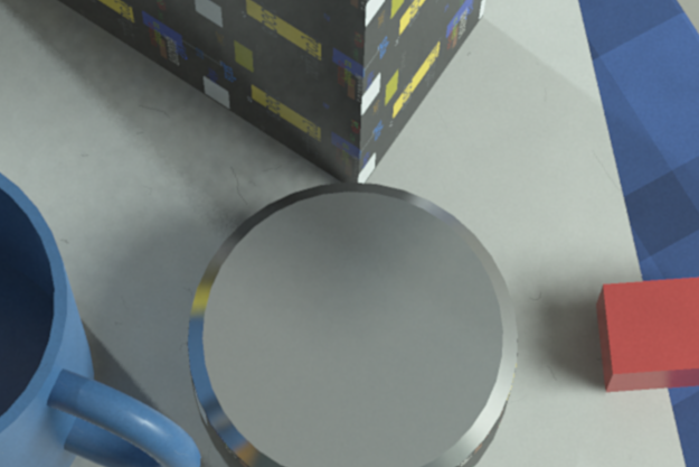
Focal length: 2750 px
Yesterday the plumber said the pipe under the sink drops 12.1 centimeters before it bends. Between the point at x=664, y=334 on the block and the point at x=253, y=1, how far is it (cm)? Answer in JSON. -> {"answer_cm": 14.5}
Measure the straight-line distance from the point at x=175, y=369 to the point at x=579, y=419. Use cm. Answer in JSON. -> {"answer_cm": 10.9}
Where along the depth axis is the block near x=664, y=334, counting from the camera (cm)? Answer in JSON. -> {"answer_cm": 72.1}
